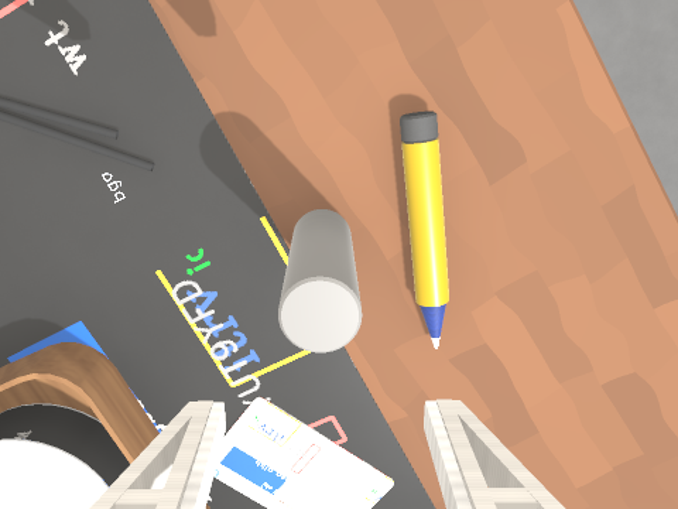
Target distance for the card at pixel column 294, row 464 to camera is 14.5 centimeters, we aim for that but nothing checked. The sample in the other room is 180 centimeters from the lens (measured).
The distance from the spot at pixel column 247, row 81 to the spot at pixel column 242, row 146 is 2.6 centimeters.
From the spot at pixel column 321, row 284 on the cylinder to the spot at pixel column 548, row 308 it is 13.8 centimeters.
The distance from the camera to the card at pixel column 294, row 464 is 27.7 centimeters.
